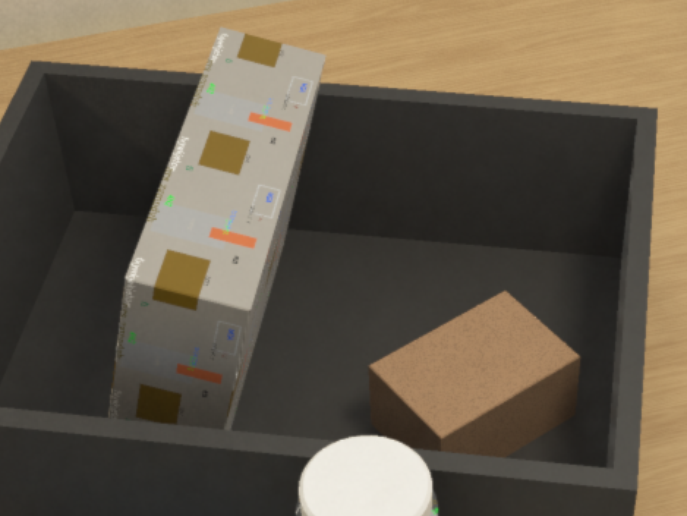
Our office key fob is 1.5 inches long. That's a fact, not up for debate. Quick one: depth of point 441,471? 30 inches.
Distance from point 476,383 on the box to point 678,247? 9 inches.
